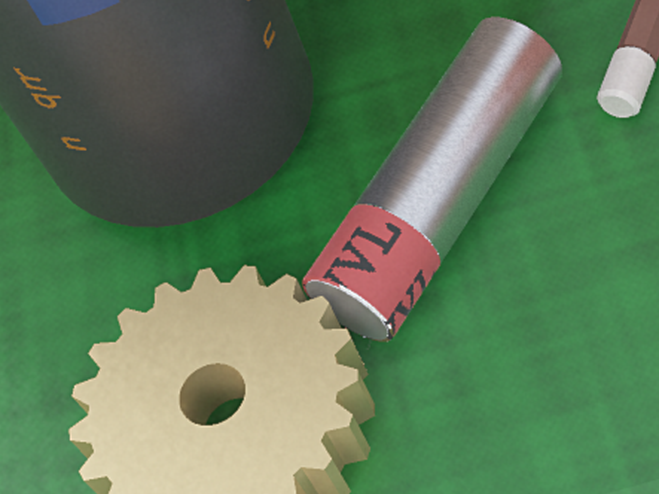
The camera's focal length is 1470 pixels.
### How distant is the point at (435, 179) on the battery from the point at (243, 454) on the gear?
0.065 meters

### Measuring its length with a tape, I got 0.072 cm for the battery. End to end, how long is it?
Roughly 0.072 meters. The 0.072 cm figure must have the wrong number or unit.

